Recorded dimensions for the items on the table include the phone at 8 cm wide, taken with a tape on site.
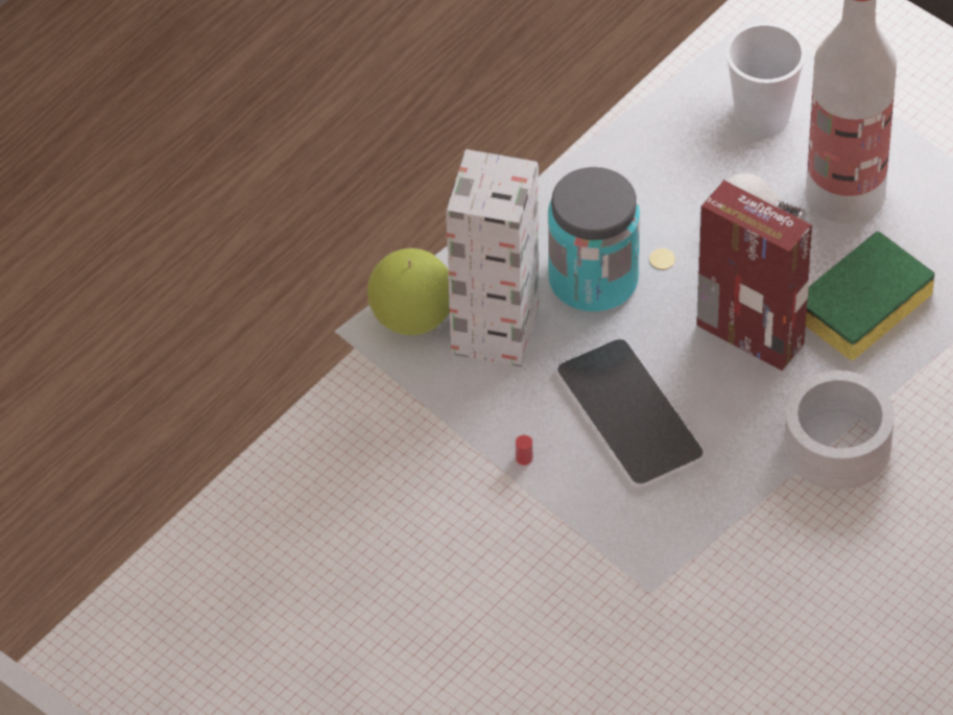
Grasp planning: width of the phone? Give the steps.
Real size = 8.0 cm (from the question)
So the width is 8.0 cm.
